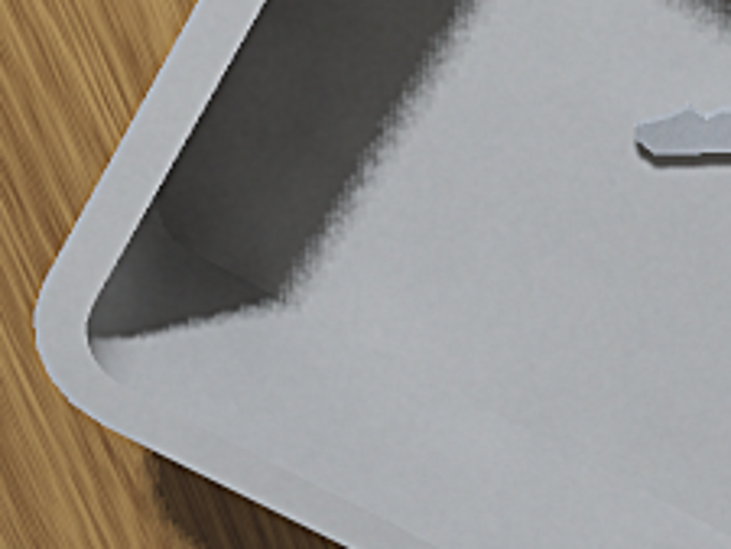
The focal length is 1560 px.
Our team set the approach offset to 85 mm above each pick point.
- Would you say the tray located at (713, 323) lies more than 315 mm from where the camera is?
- no
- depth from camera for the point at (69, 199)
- 254 mm
